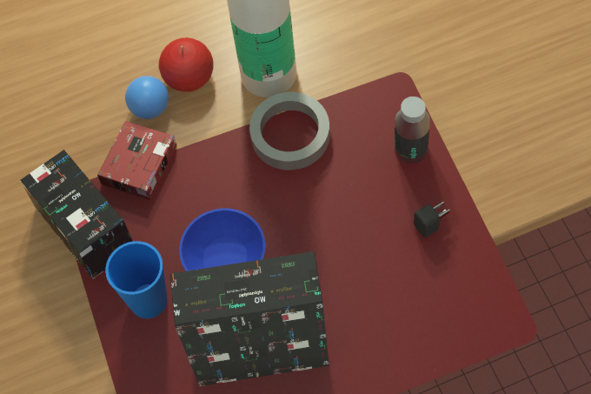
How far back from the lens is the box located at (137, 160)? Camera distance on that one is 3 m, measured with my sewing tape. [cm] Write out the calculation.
Distance ≈ 300.0 cm (as stated)
Answer: 300.0 cm
